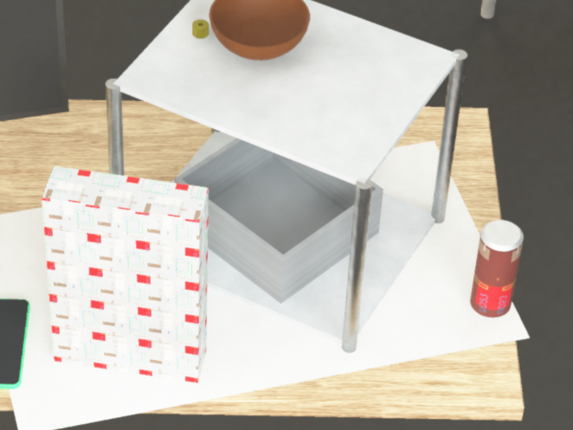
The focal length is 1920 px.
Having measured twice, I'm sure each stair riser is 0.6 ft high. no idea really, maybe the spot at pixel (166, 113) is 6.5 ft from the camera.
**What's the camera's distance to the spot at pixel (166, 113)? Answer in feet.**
9 ft

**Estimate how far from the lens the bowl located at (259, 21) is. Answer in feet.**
7.9 ft

